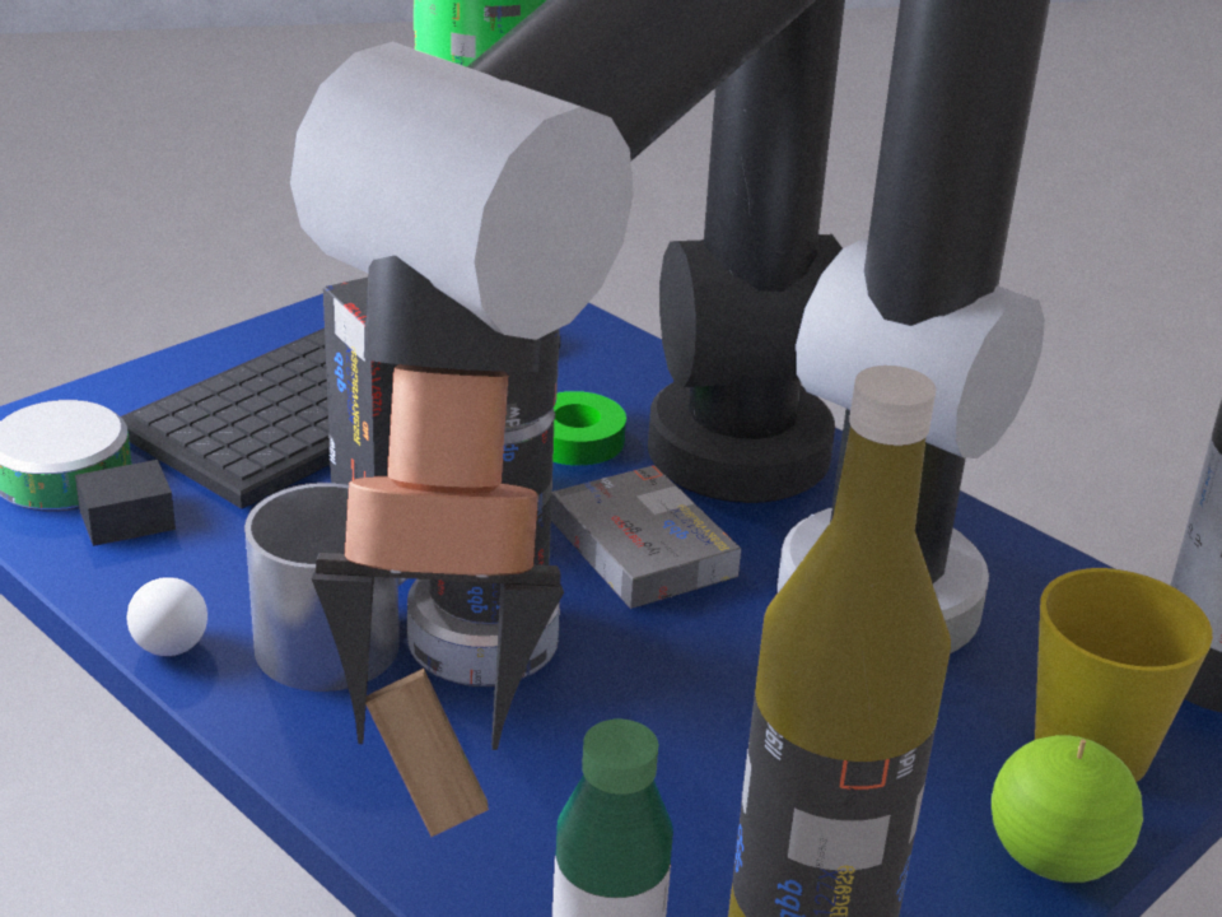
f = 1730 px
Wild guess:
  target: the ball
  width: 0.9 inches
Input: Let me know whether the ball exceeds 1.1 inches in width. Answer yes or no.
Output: yes
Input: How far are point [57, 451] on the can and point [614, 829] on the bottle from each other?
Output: 20.9 inches
